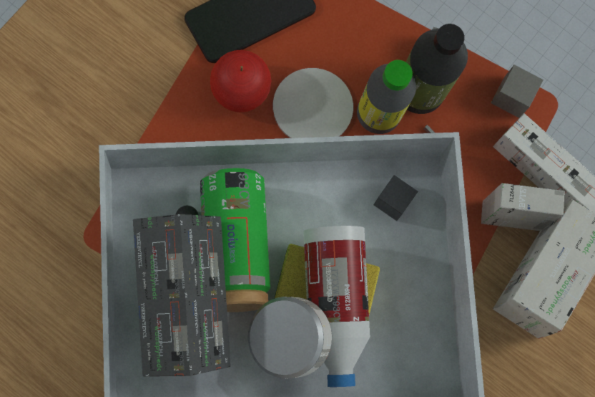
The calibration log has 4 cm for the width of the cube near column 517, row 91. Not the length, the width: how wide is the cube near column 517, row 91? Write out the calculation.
Actual size ≈ 4.0 cm, as given
So the width is 4.0 cm.
